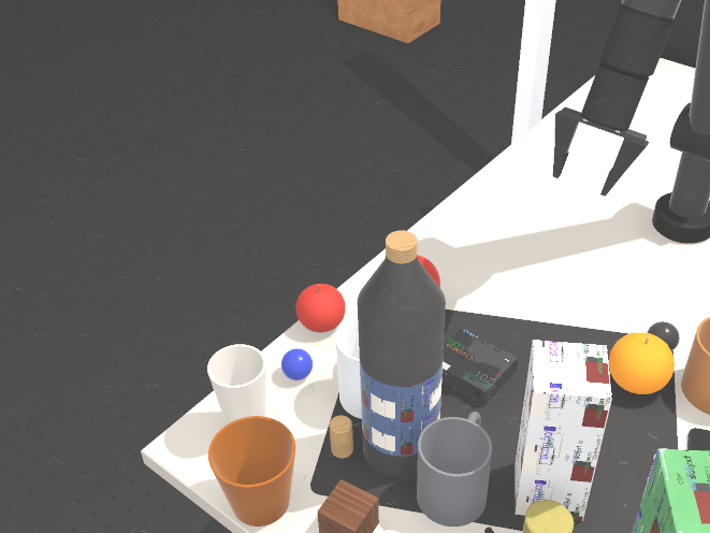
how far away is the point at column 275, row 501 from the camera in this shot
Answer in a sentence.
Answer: Seen from the camera, the point at column 275, row 501 lies at a depth of 947 millimetres.
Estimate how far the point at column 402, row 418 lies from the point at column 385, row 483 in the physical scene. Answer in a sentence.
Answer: From the point at column 385, row 483 to the point at column 402, row 418 it is 106 millimetres.
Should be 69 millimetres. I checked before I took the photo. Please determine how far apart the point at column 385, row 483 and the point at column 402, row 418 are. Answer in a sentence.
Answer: The direct distance between the point at column 385, row 483 and the point at column 402, row 418 works out to 69 millimetres.
